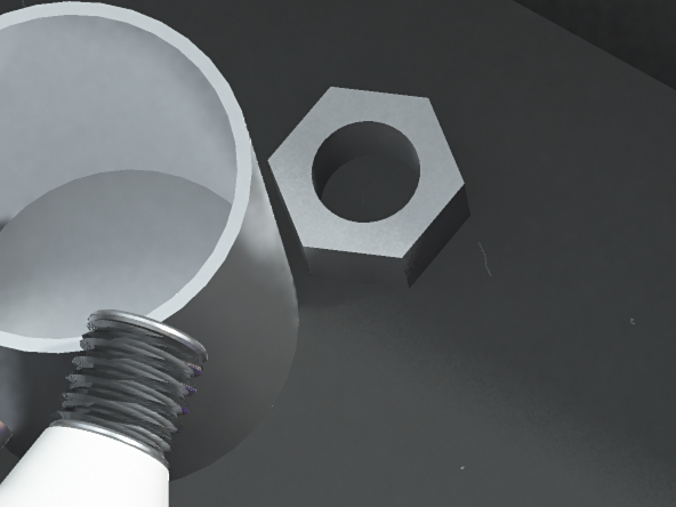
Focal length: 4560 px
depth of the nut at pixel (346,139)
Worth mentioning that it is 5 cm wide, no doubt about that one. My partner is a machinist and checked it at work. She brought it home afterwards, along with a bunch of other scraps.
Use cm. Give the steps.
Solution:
Actual span = 5.0 cm (your figure)
Endpoints: (289, 220), (451, 154)
Span in pixels = √((451 - 289)² + (220 - 154)²) = 175 px
Depth = focal length · actual span / span in pixels = 4560 · 5.0 / 175 = 130.3 cm
